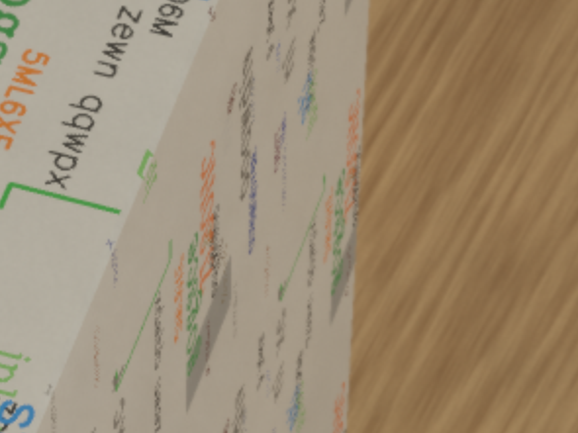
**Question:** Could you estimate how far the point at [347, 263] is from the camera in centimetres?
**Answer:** 74 centimeters.

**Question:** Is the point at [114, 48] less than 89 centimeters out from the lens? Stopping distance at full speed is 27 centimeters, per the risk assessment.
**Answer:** Yes.

